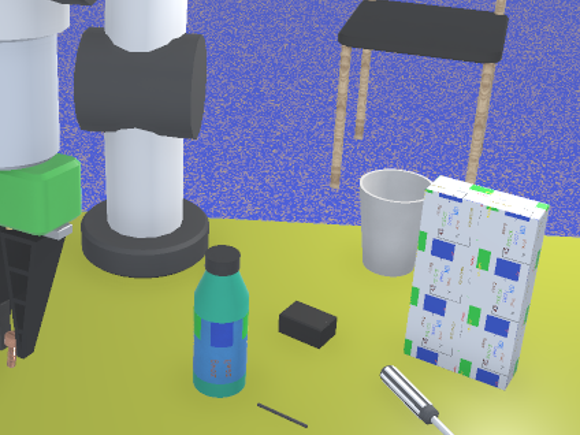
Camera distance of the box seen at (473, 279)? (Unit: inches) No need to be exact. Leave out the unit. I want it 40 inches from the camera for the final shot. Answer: 33
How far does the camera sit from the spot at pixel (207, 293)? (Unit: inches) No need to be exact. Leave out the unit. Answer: 32
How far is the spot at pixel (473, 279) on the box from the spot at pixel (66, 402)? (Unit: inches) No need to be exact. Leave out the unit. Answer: 15
